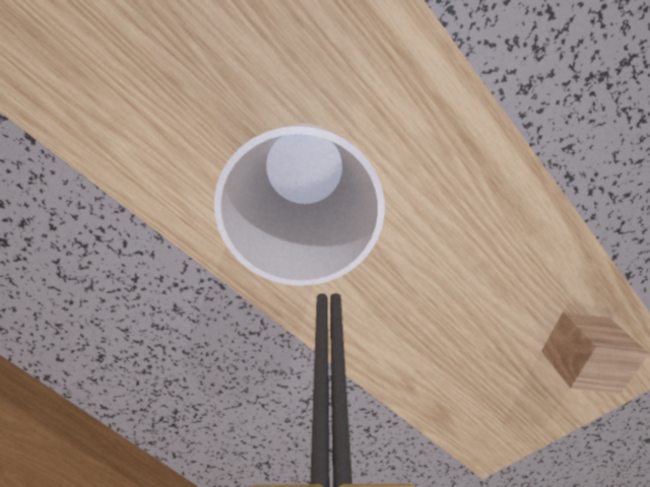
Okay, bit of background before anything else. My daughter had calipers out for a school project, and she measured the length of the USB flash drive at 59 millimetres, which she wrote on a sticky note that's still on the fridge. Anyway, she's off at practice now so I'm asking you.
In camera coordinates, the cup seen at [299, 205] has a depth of 257 millimetres.
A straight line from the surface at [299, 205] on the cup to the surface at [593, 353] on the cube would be 237 millimetres long.
